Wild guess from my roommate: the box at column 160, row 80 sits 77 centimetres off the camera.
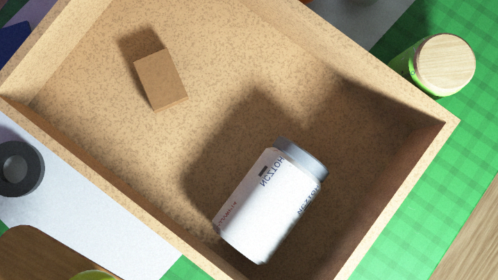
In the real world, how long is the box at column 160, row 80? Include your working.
Distance ~ 77.5 cm
Edge pixels: (149, 54), (171, 106)
Apparent span = sqrt((171 - 149)**2 + (106 - 54)**2) = 56 px
Focal length ~ 710 px
Actual span = distance * apparent span / focal length = 77.5 * 56 / 710 = 6.1 cm
